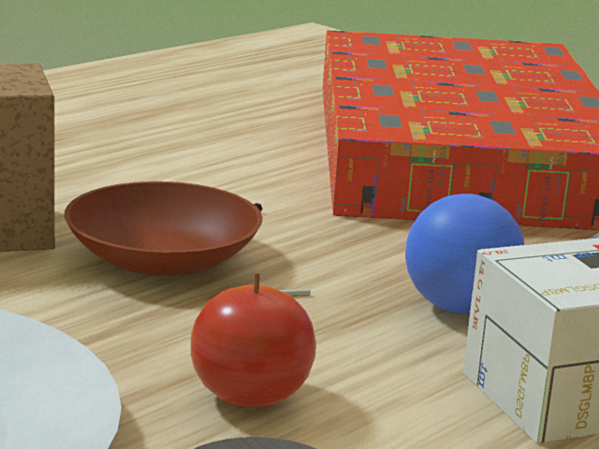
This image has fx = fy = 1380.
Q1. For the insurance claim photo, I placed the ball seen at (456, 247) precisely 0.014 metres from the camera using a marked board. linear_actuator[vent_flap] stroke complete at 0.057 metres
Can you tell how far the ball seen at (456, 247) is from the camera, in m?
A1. Roughly 0.737 metres. The 0.014 metres figure must have the wrong number or unit.

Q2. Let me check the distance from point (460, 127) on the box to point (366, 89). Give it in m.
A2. 0.102 metres

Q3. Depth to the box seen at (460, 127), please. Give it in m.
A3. 0.926 metres

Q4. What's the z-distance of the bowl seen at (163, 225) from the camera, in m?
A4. 0.854 metres

